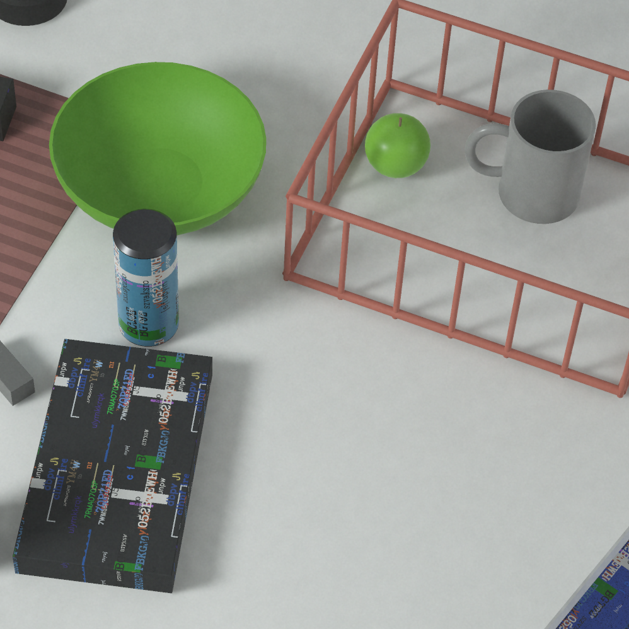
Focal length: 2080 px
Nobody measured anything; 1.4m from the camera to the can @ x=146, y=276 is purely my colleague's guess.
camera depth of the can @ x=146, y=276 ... 1.7m.
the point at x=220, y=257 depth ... 1.9m.
